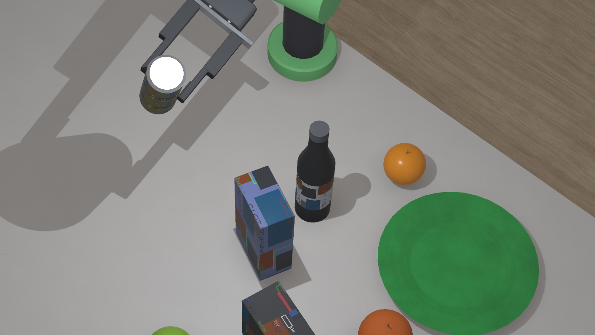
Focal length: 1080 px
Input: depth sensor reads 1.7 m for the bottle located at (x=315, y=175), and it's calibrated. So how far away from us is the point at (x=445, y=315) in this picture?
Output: 1.73 m
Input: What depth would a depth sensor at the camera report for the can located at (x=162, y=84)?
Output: 1.45 m
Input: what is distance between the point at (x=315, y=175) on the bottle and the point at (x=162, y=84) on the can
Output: 0.35 m
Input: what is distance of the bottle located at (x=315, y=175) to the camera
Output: 1.7 m
